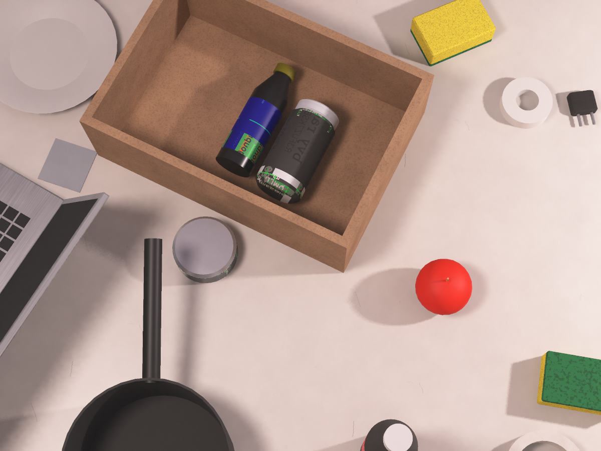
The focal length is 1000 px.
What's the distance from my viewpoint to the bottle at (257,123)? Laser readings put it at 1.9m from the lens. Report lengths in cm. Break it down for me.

Depth ≈ 190.0 cm, as given
Answer: 190.0 cm
